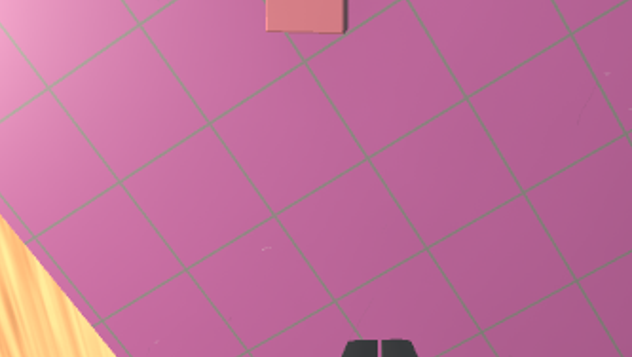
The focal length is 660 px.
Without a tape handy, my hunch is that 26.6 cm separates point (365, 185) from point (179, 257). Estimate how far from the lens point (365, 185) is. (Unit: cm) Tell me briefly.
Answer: Looks like 28 cm.
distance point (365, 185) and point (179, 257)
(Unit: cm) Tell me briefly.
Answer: ~9 cm
